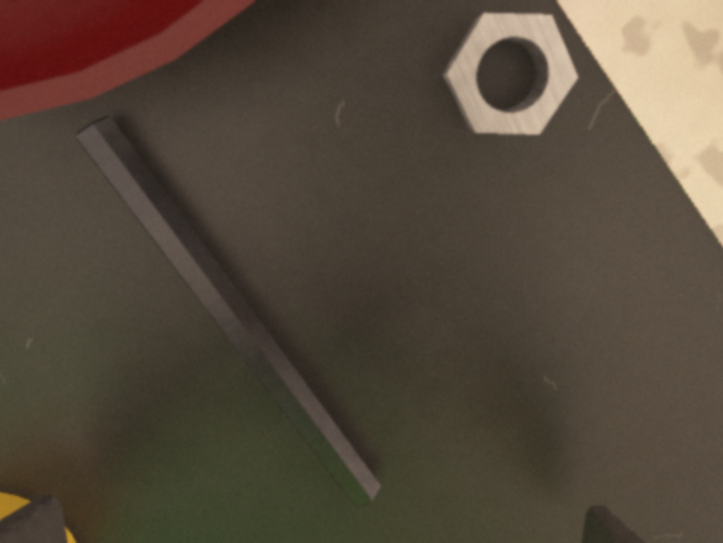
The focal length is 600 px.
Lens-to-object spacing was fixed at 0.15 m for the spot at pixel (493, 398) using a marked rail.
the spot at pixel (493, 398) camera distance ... 0.15 m
